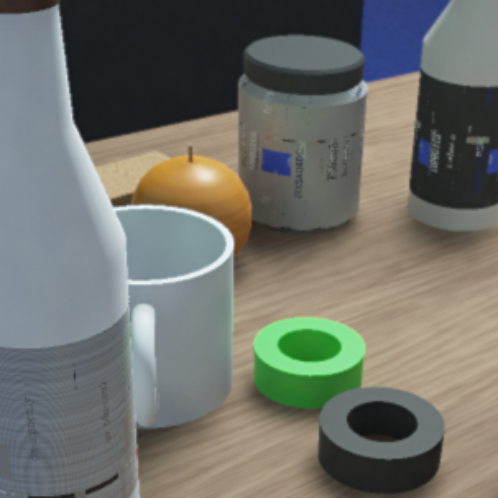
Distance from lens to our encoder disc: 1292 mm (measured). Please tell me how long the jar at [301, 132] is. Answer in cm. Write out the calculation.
Distance ≈ 68.0 cm
Opposite edges: (303, 36), (303, 234)
Apparent size = 234 - 36 = 198 px
Focal length ≈ 1110 px
Real size = distance × apparent size / focal length = 68.0 × 198 / 1110 = 12.1 cm
